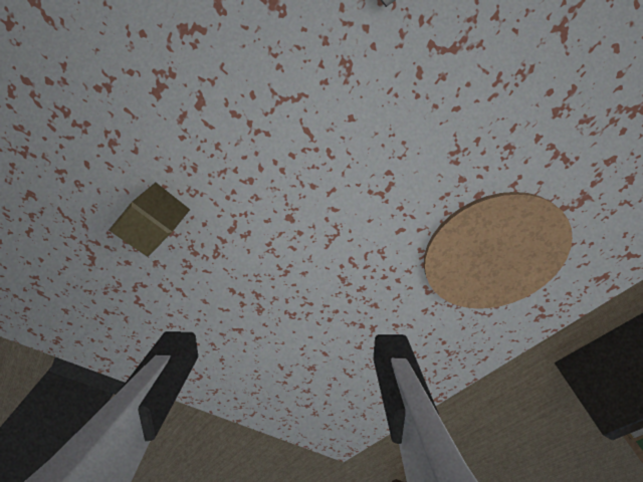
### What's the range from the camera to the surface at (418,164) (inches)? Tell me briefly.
Somewhere near 7.3 in.

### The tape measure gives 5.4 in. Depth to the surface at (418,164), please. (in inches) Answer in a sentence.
I'll go with the given 5.4 in.

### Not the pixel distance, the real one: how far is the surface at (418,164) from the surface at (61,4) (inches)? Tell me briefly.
5.6 in

